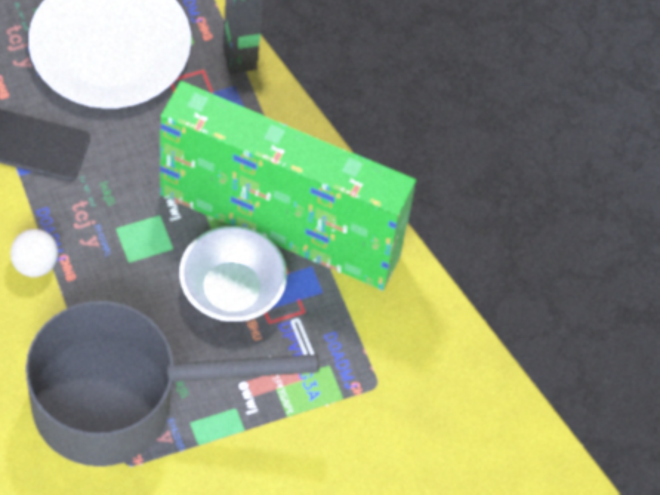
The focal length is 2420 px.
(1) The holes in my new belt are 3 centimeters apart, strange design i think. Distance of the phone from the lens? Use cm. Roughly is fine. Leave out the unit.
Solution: 303
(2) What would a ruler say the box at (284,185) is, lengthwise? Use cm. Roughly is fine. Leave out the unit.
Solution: 31
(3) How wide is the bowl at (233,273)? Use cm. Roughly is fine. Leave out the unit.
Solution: 13
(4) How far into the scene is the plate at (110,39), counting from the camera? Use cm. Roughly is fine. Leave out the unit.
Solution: 311
